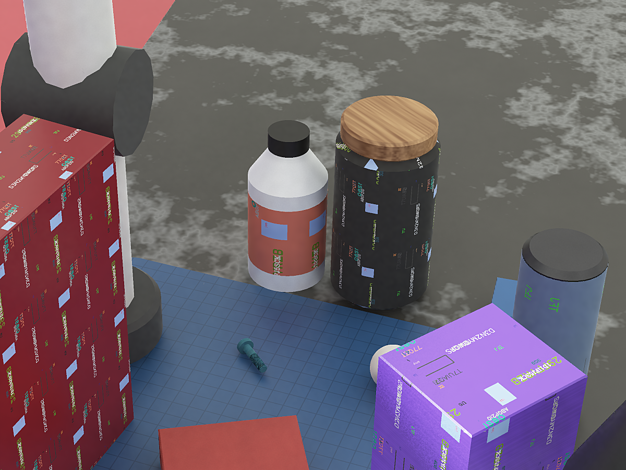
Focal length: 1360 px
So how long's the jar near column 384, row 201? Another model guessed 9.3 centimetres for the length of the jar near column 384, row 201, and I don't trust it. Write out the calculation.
Depth ≈ 97.3 cm
Endpoints: (373, 309), (392, 95)
Size in pixels = √((392 − 373)² + (309 − 95)²) = 215 px
Actual size = depth × size in pixels ÷ focal length = 97.3 × 215 ÷ 1360 = 15.4 cm
